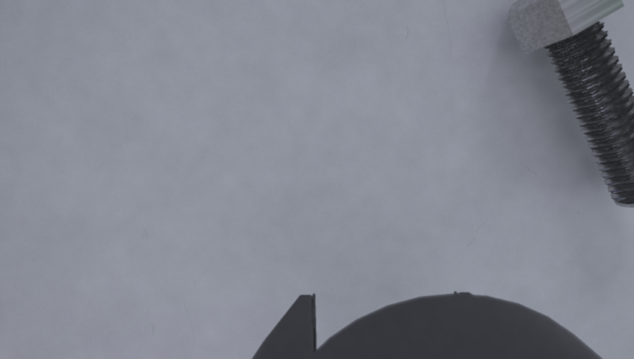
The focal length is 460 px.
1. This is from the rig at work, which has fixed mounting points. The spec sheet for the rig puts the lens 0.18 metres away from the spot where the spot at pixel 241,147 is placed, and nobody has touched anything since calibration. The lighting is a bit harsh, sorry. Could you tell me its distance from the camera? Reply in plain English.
The distance from the camera to the spot at pixel 241,147 is 0.18 metres.
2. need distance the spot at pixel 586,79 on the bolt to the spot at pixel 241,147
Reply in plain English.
The direct distance between the spot at pixel 586,79 on the bolt and the spot at pixel 241,147 works out to 0.128 metres.
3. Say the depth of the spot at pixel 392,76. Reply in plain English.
The range from the camera to the spot at pixel 392,76 is 0.178 metres.
